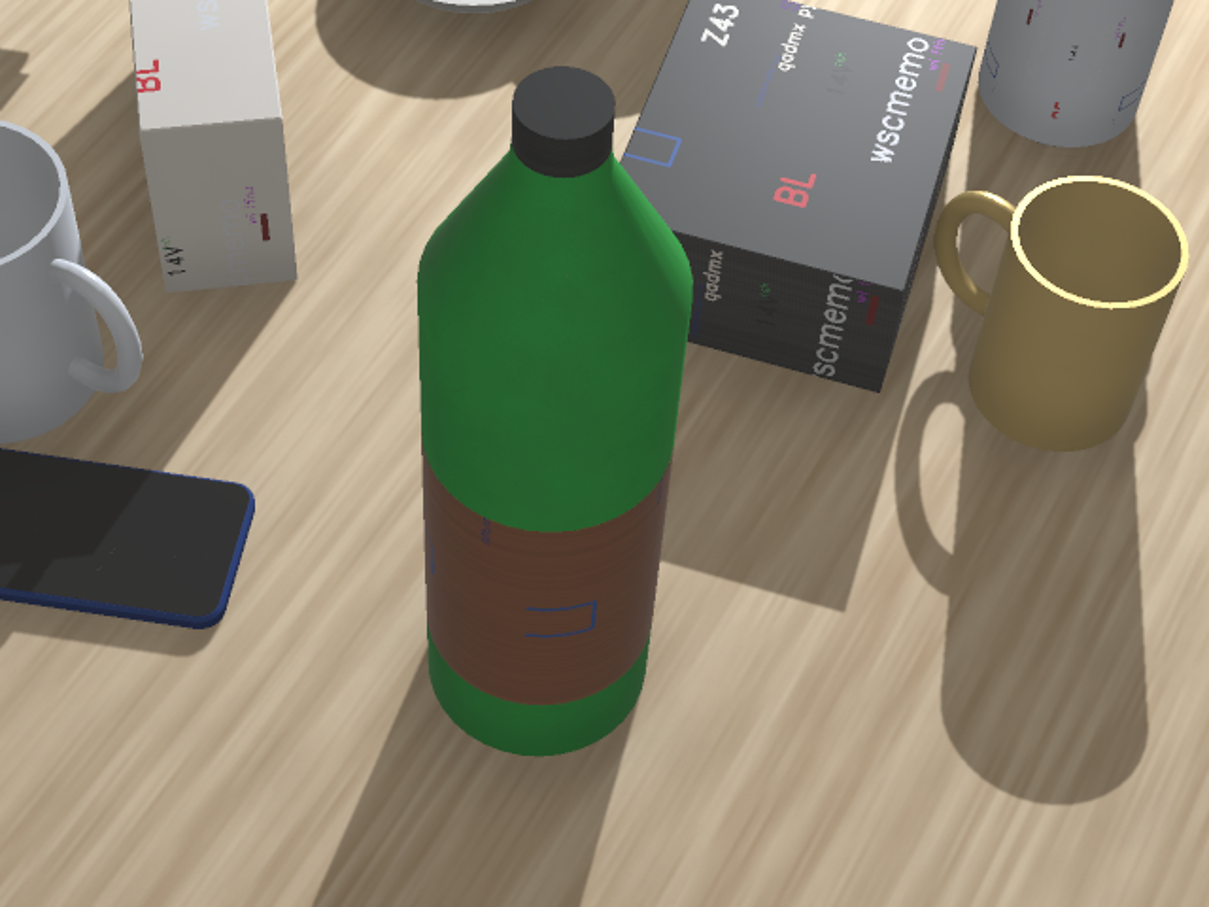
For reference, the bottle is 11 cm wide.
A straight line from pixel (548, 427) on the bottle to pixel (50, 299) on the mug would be 38.2 cm long.
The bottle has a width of 11 cm.
